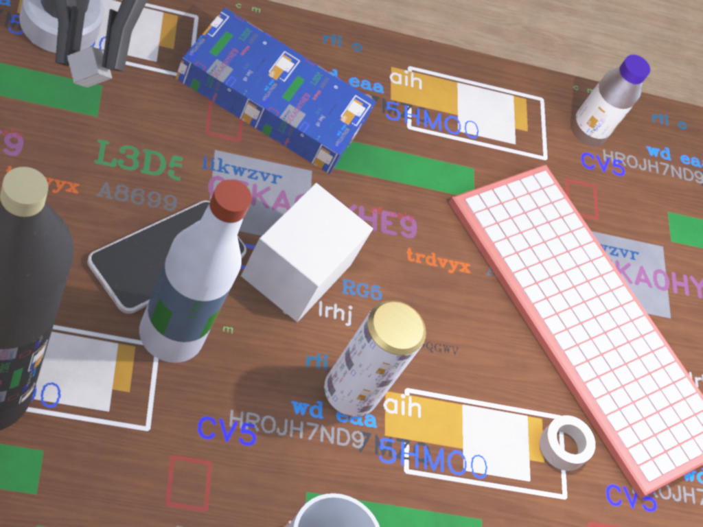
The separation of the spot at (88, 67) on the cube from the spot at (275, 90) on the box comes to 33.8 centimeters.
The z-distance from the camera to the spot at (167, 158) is 98.5 centimeters.
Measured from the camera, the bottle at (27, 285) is 70.4 centimeters away.
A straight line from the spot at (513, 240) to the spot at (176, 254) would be 30.4 centimeters long.
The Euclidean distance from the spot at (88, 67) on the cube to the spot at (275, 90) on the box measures 33.8 centimeters.
